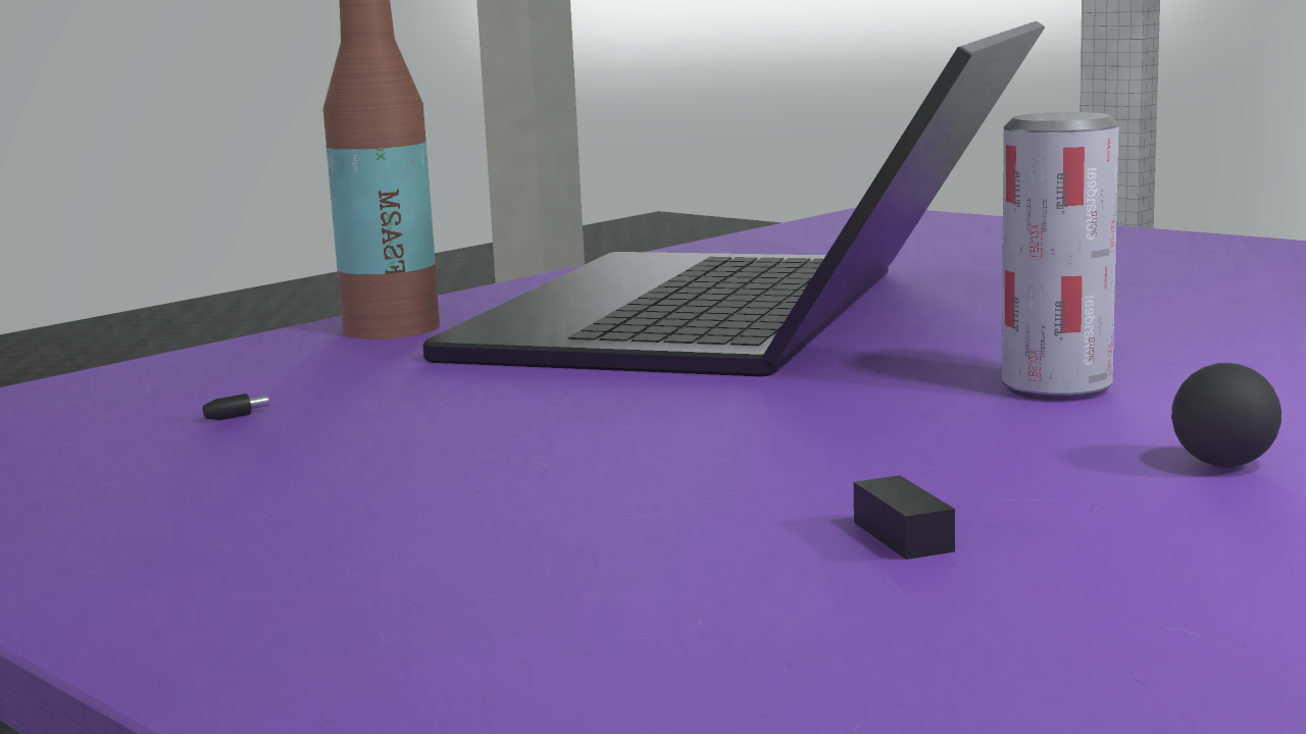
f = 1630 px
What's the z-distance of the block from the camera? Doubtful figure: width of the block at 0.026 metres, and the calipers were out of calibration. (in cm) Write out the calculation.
Physical size ≈ 2.6 cm
Edges: (886, 545), (921, 488)
Size in the image = √((921 - 886)² + (545 - 488)²) = 67 px
Distance from the camera = focal length · physical size / size in the image = 1630 · 2.6 / 67 = 63.3 cm
